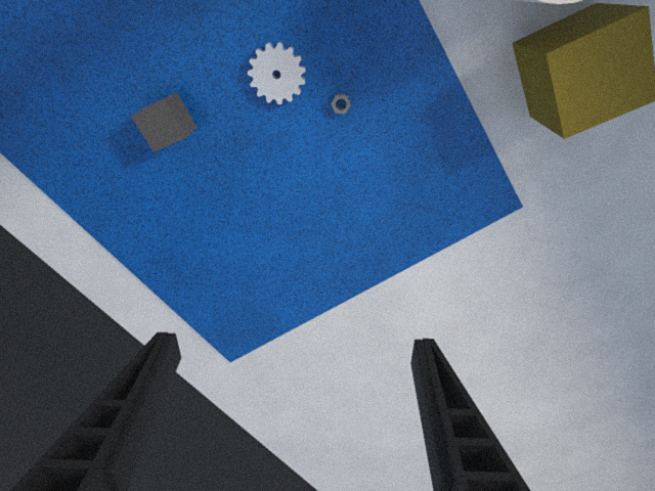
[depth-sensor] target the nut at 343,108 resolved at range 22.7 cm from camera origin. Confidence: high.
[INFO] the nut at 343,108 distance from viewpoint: 22.7 cm
